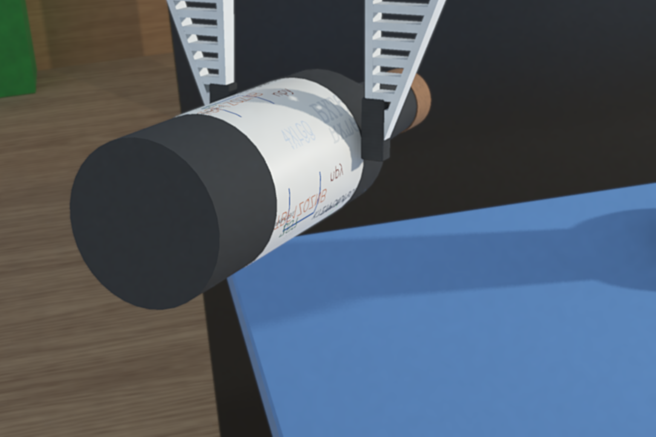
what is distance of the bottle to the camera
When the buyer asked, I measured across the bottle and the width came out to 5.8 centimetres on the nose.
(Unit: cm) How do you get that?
Real span ≈ 5.8 cm (your figure)
Edges: (200, 108), (256, 259)
Span in the image = √((256 − 200)² + (259 − 108)²) = 161 px
Focal length ≈ 1220 px
Distance = focal length × real span ÷ span in the image = 1220 × 5.8 ÷ 161 = 44.0 cm
